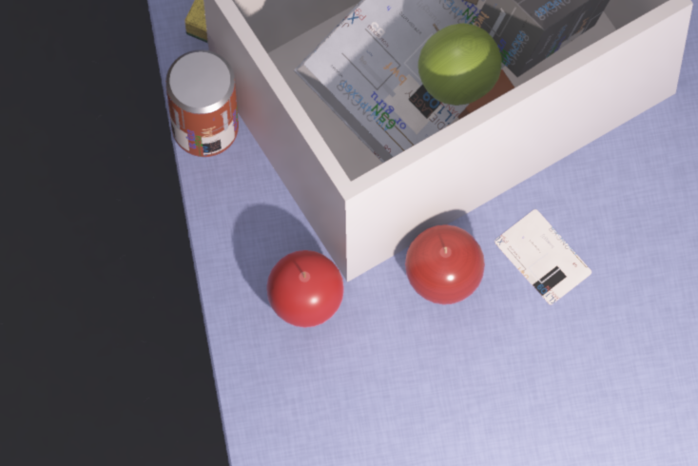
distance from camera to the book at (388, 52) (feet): 11.9
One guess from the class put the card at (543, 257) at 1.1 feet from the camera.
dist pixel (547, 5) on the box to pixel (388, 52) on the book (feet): 0.5
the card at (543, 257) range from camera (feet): 12.2
